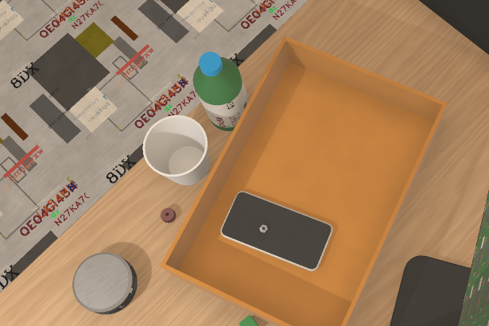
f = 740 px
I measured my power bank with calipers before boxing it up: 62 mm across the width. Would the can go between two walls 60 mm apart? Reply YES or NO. NO
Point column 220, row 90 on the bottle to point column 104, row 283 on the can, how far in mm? 316
